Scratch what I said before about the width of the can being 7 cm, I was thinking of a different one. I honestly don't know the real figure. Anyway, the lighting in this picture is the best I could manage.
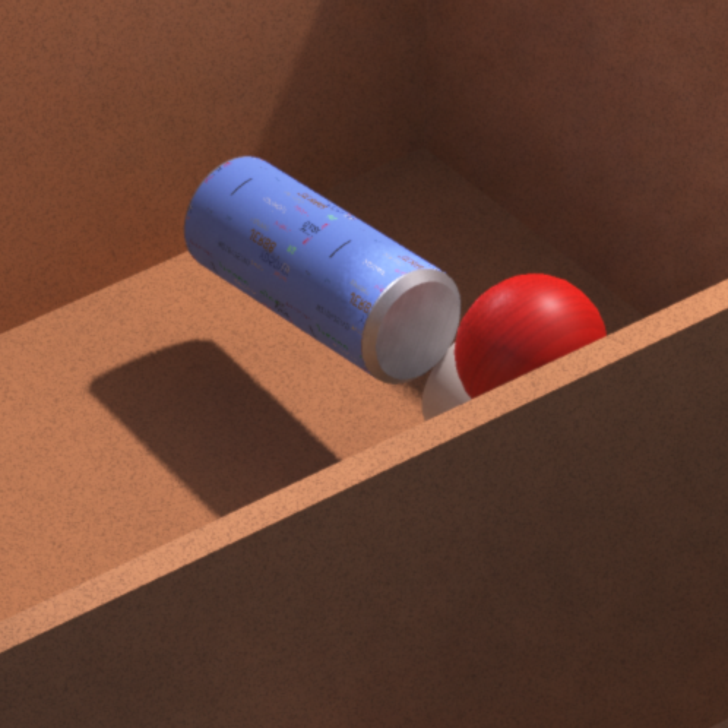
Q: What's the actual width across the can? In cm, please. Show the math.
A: Distance from the camera: about 233.4 cm
Edges: (289, 321), (355, 217)
Apparent span = sqrt((355 - 289)^2 + (321 - 217)^2) = 123 px
Focal length: about 5480 px
Real span = distance from the camera * apparent span / focal length = 233.4 * 123 / 5480 = 5.2 cm
